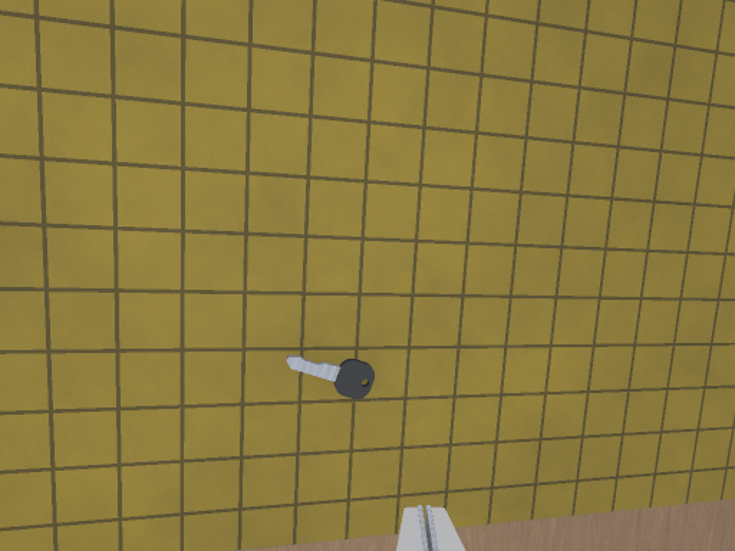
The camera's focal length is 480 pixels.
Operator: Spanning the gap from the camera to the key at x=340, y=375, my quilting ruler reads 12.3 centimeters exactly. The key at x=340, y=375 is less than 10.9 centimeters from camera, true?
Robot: no
